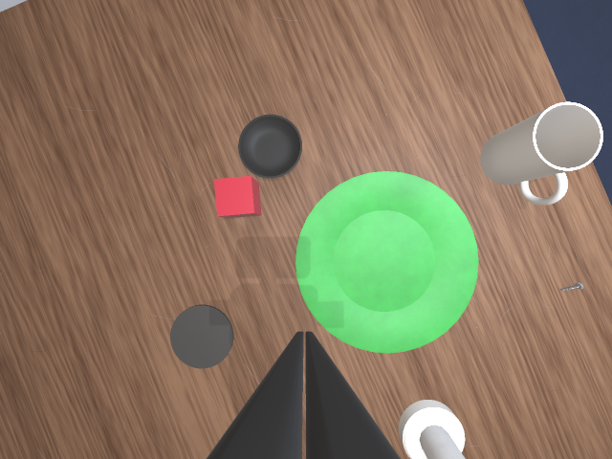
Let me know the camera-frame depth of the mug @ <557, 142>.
34.5 cm

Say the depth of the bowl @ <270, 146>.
39 cm

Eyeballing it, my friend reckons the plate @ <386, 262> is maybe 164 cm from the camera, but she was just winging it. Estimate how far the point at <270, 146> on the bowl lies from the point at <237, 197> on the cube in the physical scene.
10.2 cm

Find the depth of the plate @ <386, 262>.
38.6 cm

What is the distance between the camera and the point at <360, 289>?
38.7 cm

